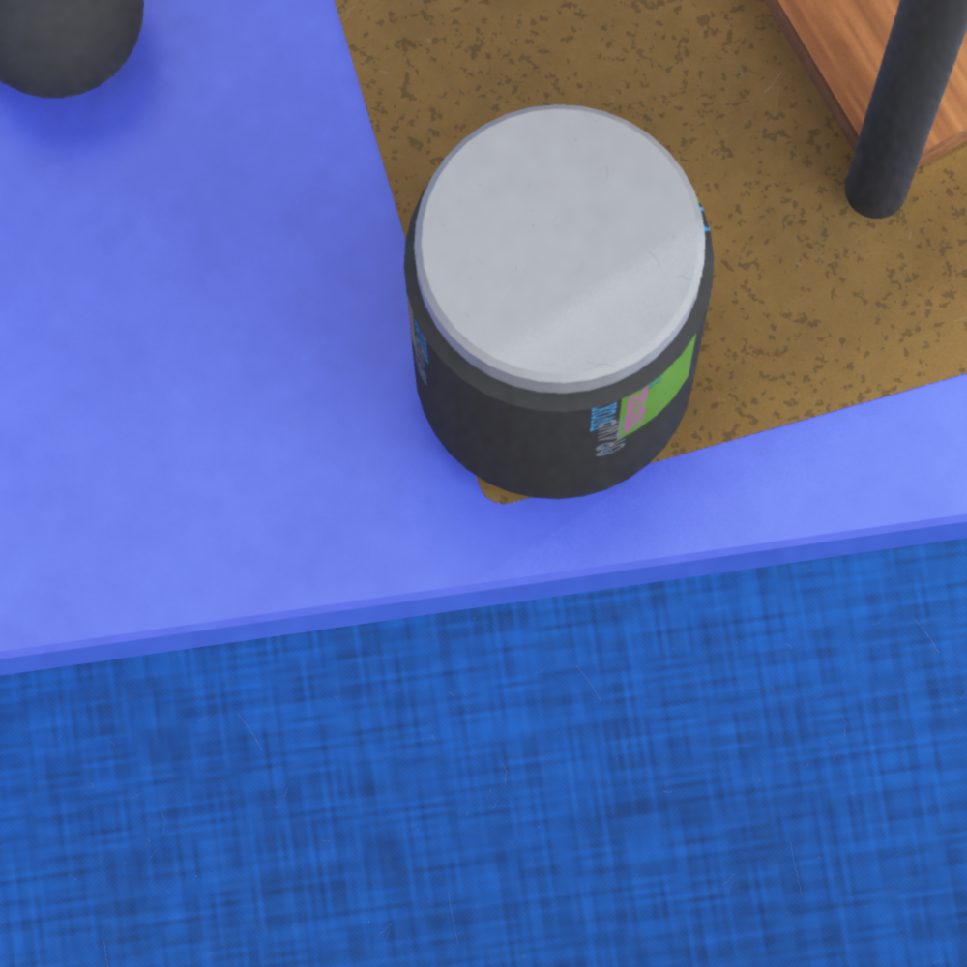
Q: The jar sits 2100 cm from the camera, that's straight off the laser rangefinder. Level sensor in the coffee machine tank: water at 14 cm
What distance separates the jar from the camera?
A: It looks closer to 92.5 cm, so I'd double-check that 2100 cm.
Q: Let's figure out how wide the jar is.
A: Looks like 8.4 cm.
